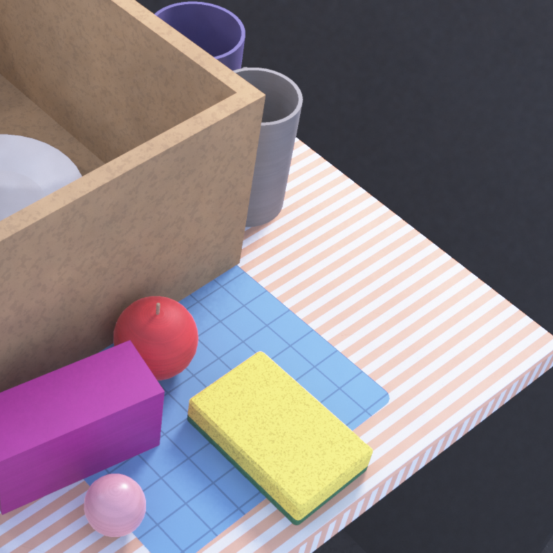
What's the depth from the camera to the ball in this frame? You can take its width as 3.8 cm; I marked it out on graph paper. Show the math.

Physical span ≈ 3.8 cm (as stated)
Edges: (84, 505), (145, 505)
Apparent span = 145 - 84 = 61 px
Focal length ≈ 1100 px
Depth = focal length × physical span / apparent span = 1100 × 3.8 / 61 = 68.5 cm
